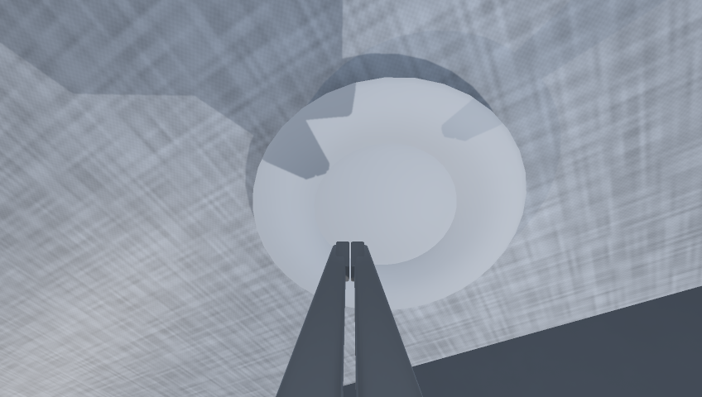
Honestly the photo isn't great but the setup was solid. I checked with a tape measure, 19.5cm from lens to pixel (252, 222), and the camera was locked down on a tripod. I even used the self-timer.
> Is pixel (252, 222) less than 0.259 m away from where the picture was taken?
yep
